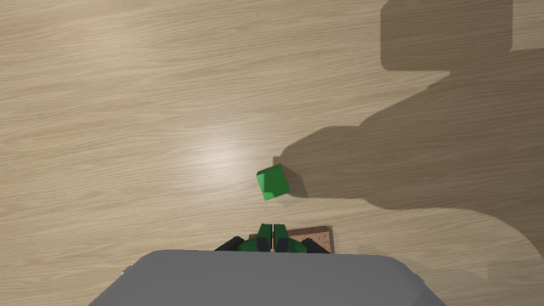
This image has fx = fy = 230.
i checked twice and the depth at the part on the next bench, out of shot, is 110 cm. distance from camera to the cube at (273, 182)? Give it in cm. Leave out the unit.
26.2
